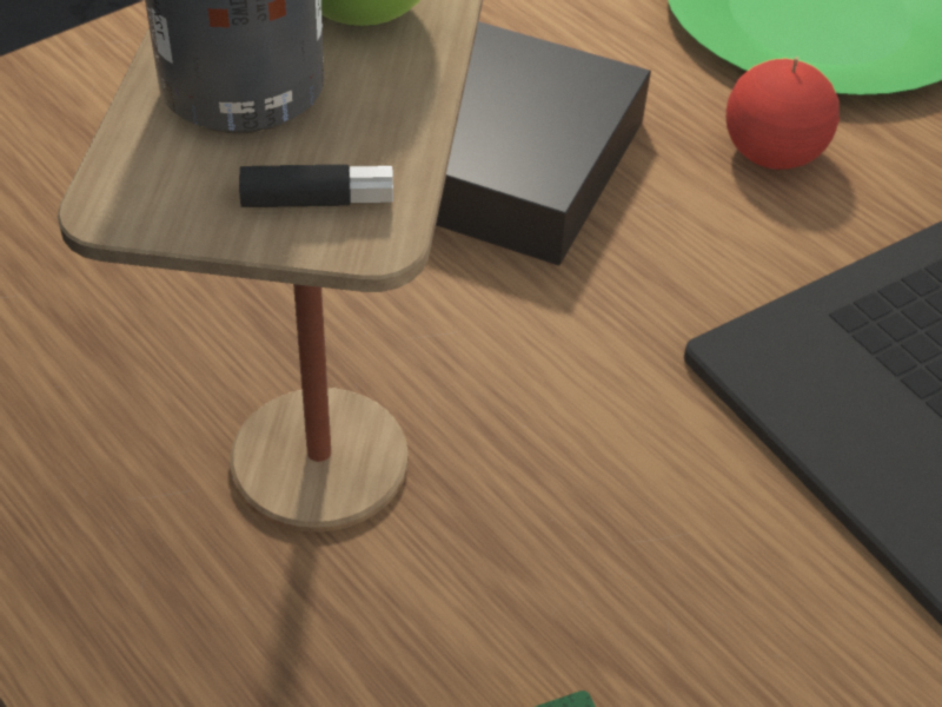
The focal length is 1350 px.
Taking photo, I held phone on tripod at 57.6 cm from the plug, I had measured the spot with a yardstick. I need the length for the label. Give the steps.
Depth = 57.6 cm, as given
Opposite edges: (239, 186), (392, 184)
Apparent span = √((392 − 239)² + (186 − 184)²) = 153 px
Actual span = depth × apparent span / focal length = 57.6 × 153 / 1350 = 6.5 cm
